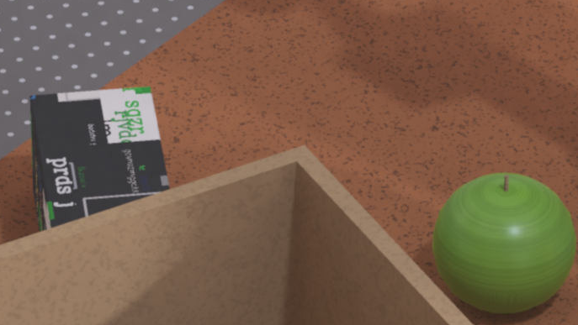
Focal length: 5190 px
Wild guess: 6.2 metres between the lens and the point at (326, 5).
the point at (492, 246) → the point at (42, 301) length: 0.29 metres
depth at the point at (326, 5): 3.17 metres
